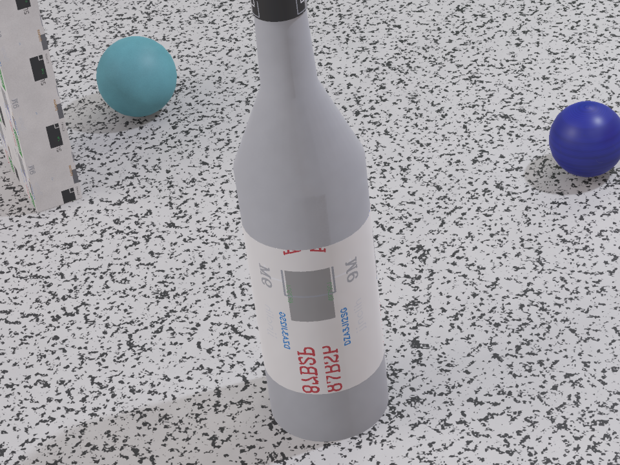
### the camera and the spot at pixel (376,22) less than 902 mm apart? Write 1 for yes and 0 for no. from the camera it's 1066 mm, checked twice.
0

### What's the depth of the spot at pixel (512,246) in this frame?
849 mm

